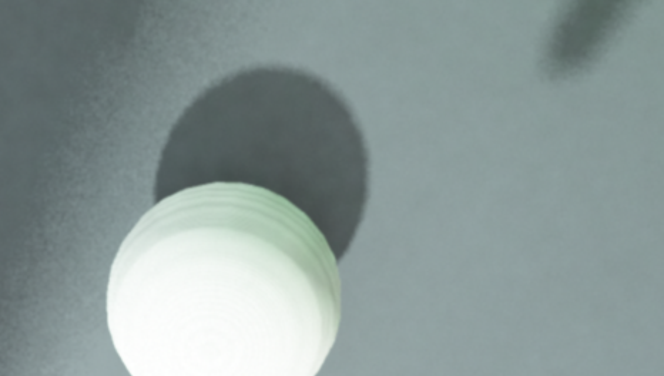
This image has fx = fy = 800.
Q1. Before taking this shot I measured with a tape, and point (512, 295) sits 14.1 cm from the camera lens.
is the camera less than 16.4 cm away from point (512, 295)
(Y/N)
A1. Y

